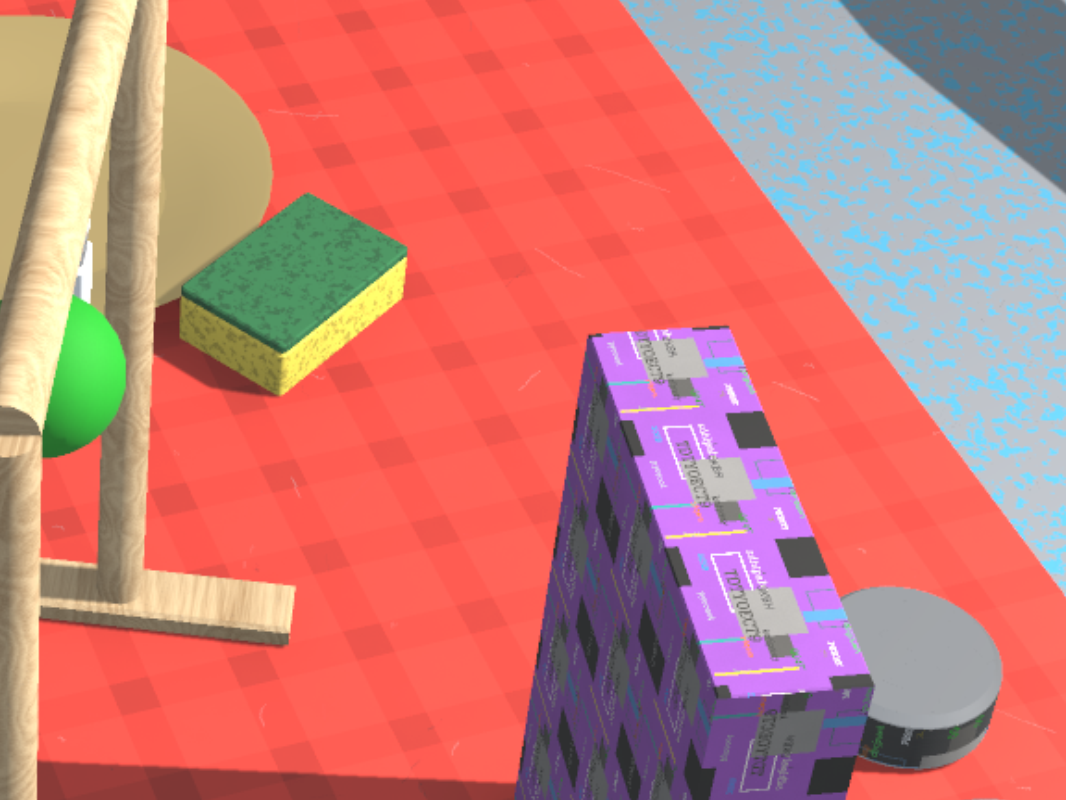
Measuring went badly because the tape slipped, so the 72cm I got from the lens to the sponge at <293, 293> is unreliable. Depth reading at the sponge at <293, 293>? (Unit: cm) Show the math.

True size ≈ 7.4 cm
Endpoints: (248, 236), (338, 347)
Apparent size = √((338 - 248)² + (347 - 236)²) = 143 px
Focal length ≈ 3140 px
Depth = focal length × true size / apparent size = 3140 × 7.4 / 143 = 162.5 cm
